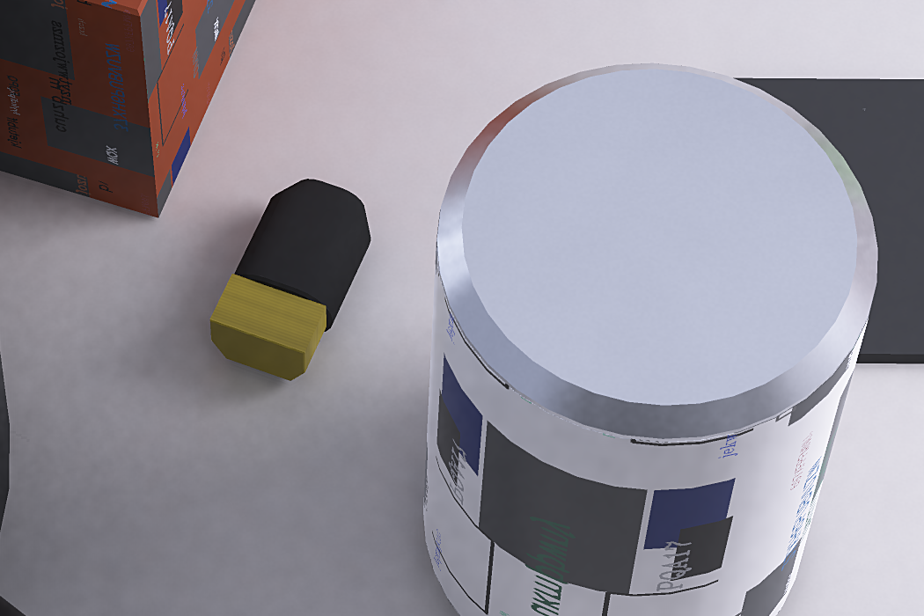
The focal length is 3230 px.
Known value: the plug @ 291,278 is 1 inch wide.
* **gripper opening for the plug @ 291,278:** 1 inch.
